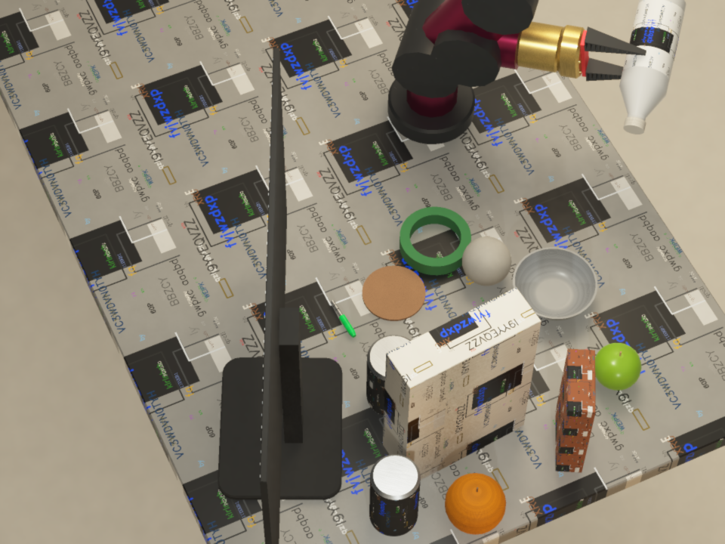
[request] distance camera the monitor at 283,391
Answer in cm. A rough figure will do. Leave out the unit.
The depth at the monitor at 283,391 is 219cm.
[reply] 219
